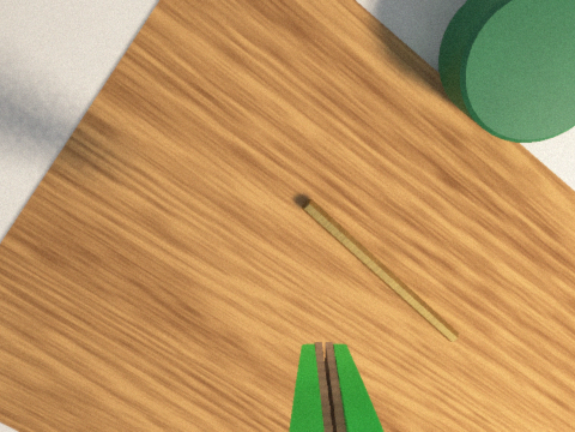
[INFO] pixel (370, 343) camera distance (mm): 223
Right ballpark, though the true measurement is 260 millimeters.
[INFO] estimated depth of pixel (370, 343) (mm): 260
